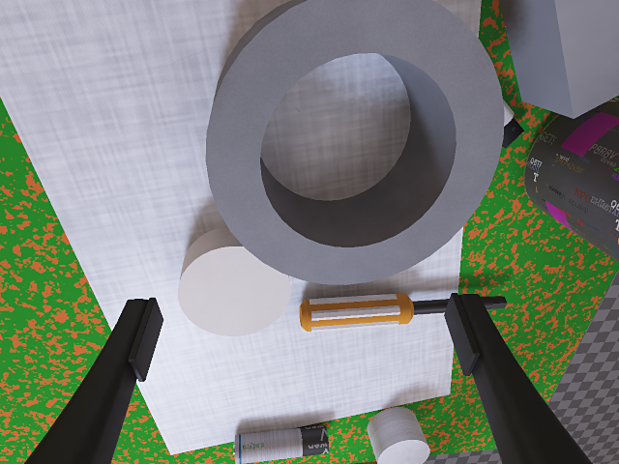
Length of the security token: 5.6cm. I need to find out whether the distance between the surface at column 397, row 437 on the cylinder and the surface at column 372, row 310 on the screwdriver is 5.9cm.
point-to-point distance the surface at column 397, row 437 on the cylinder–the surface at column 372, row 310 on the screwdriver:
11.4cm
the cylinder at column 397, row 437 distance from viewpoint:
28.7cm
